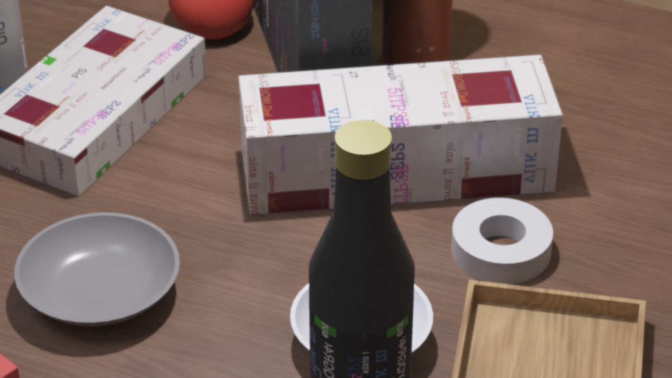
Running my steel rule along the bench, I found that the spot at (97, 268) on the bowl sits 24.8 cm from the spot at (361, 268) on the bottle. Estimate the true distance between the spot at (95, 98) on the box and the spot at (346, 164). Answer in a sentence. It comes to 34.7 cm.
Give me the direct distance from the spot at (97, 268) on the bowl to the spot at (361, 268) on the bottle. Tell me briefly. From what you told me, 24.8 cm.
